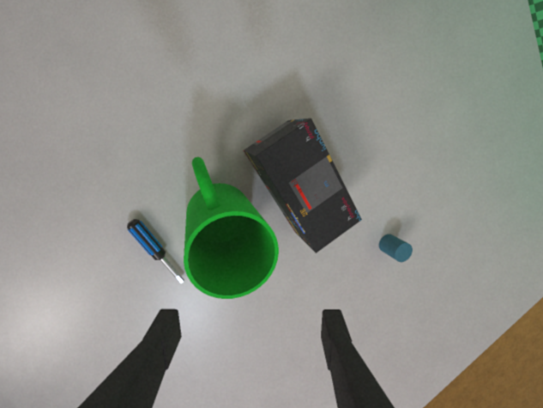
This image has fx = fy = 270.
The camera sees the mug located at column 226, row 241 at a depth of 30.1 cm.
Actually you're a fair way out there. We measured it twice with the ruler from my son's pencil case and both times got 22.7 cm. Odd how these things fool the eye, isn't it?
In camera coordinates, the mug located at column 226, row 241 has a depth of 22.7 cm.
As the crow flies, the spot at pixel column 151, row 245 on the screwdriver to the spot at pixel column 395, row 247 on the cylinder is 21.9 cm.
